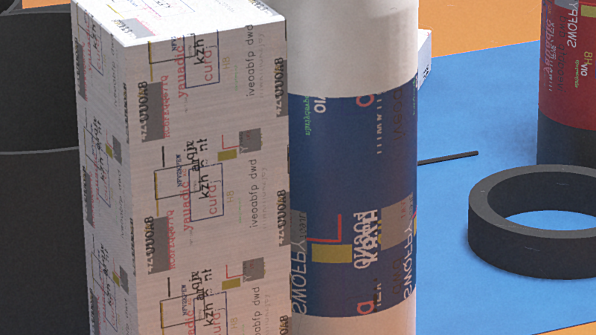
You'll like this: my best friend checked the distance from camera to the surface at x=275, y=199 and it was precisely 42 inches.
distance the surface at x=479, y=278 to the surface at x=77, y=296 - 10.5 inches
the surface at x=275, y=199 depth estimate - 42 inches
